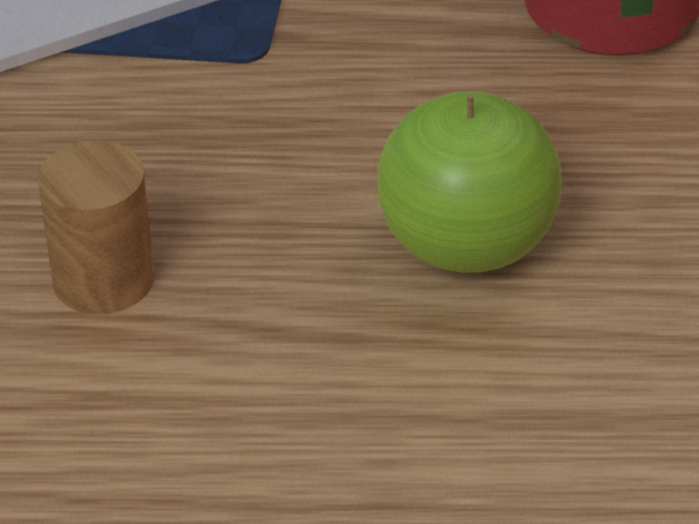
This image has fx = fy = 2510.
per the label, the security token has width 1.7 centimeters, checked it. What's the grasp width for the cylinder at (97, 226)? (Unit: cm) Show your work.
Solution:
Distance from the camera ≈ 94.3 cm
Opposite edges: (46, 233), (149, 220)
Apparent size = √((149 - 46)² + (233 - 220)²) = 104 px
Physical size = distance from the camera × apparent size / focal length = 94.3 × 104 / 2510 = 3.9 cm
